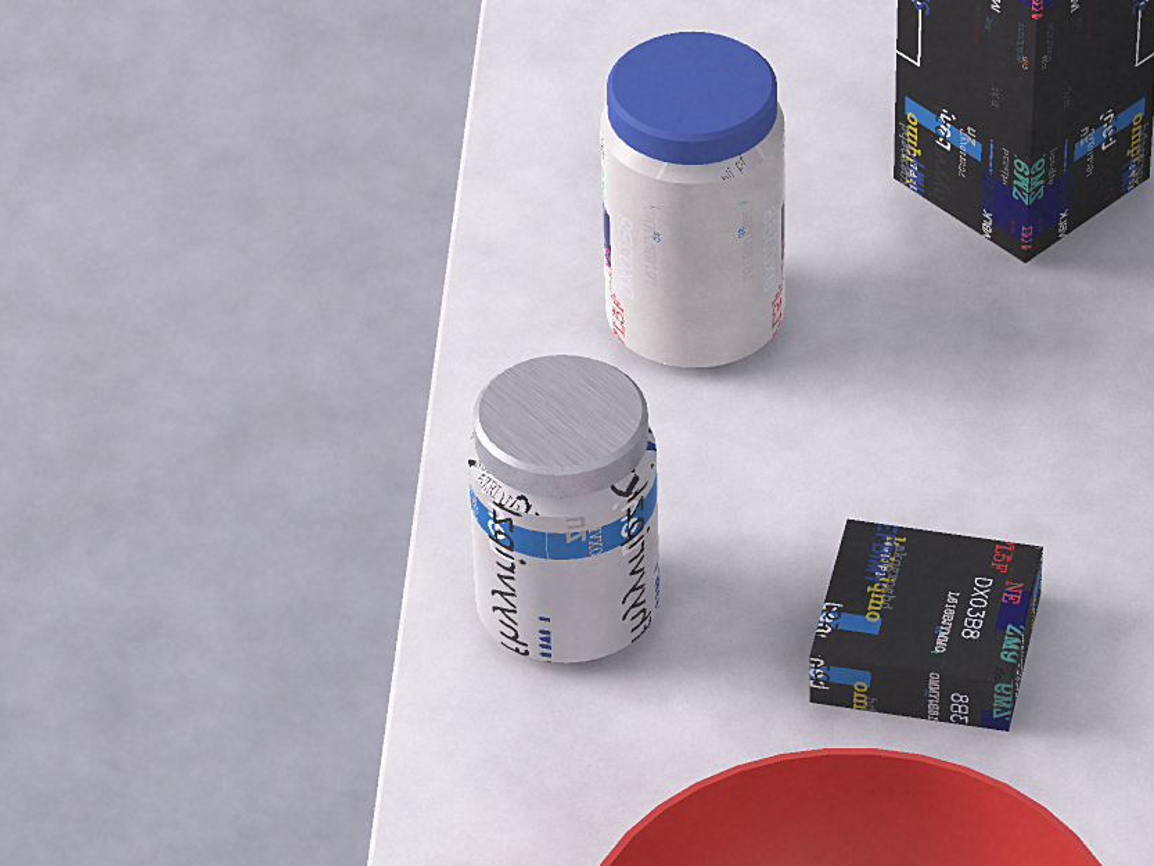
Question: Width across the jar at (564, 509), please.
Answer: 7 centimetres

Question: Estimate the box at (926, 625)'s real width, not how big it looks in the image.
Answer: Probably around 8 centimetres.

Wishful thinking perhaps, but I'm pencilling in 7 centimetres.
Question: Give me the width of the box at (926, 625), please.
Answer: About 8 centimetres across.

